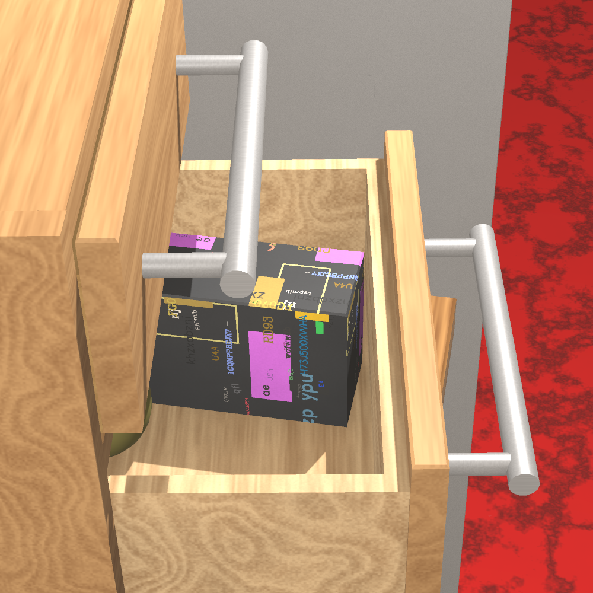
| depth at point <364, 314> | 23.3 inches |
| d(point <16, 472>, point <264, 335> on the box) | 5.6 inches |
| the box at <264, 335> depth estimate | 20.2 inches |
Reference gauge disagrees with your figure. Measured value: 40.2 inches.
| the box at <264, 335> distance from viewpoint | 40.2 inches |
